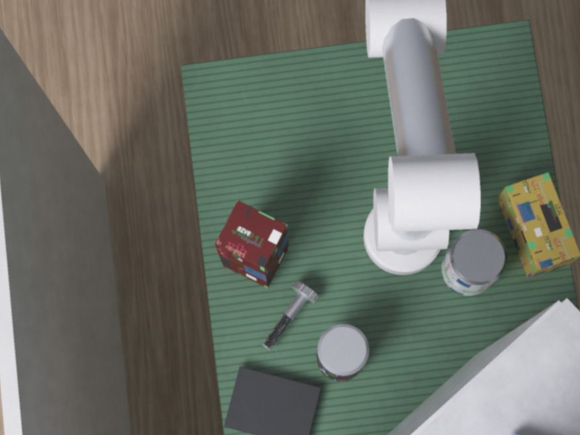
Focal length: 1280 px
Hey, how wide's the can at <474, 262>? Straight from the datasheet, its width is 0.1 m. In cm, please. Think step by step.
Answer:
True size = 10.0 cm (as stated)
No estimate is needed, so the answer is 10.0 cm.
